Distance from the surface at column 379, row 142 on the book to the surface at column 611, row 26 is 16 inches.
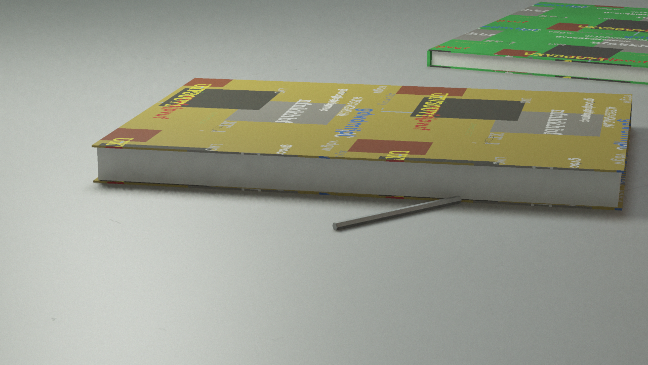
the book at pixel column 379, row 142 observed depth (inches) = 28
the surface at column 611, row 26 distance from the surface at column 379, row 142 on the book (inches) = 16
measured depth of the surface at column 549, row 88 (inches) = 36
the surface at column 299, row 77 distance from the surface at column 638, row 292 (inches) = 17
